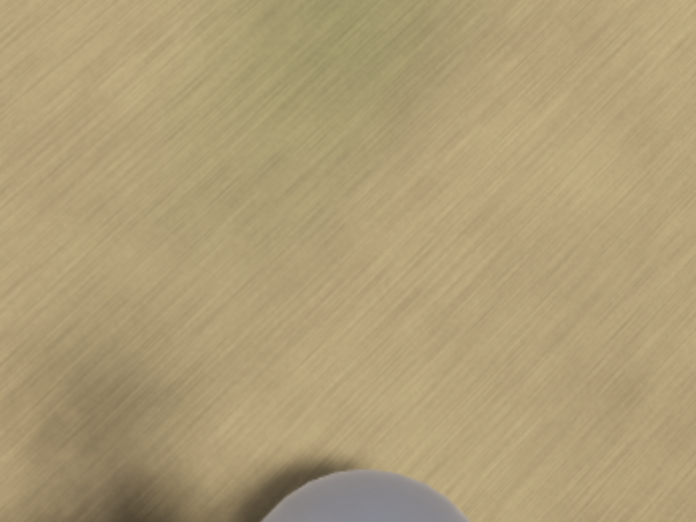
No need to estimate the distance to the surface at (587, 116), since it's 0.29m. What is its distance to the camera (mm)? 290
